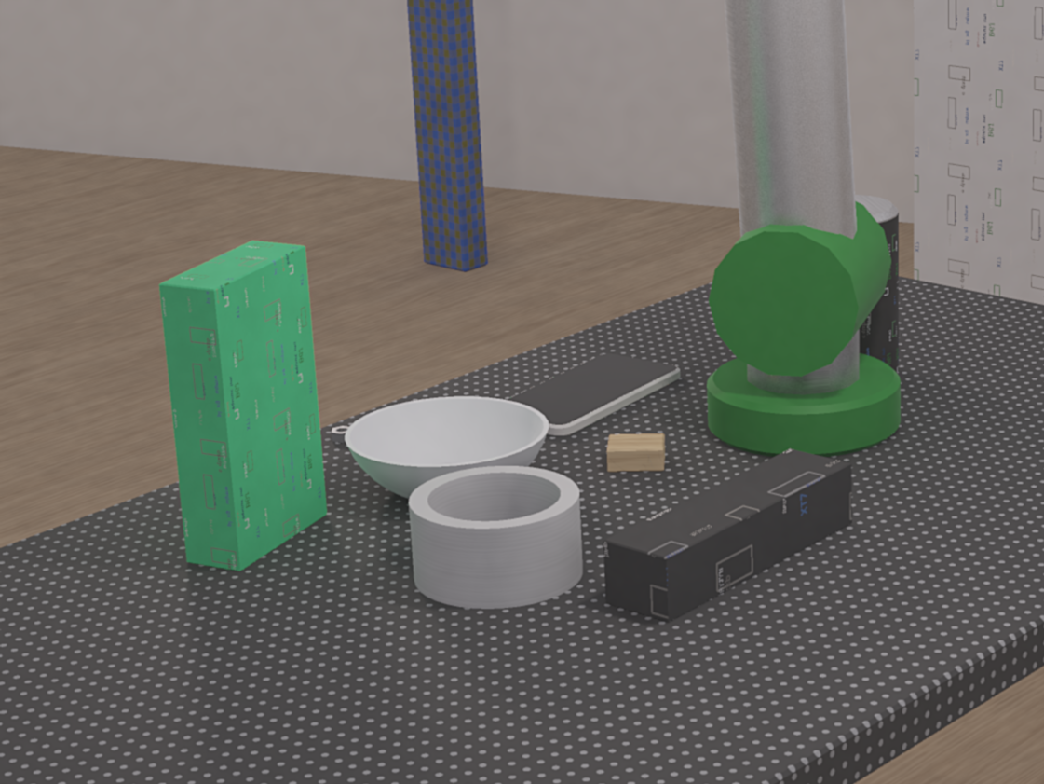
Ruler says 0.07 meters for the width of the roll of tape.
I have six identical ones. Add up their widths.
0.42 meters
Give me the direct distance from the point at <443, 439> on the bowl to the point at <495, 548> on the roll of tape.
Around 0.18 meters
